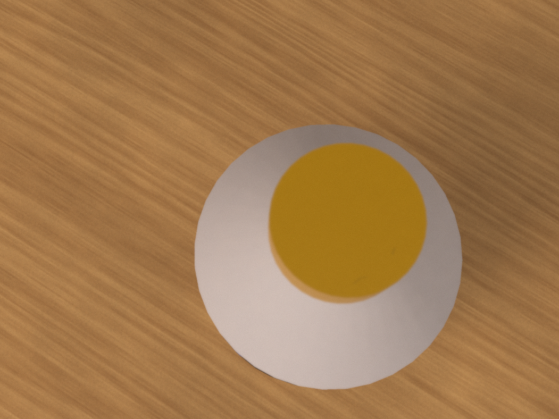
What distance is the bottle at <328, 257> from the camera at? I'd say 0.146 metres.
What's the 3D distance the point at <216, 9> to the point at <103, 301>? Approximately 0.121 metres.
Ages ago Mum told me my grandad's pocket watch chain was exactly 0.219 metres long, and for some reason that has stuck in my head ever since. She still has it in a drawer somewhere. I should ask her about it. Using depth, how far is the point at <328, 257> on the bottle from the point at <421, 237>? About 0.018 metres, straight-line.
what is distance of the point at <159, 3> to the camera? About 0.306 metres.
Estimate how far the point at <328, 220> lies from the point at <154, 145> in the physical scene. Roughly 0.159 metres.
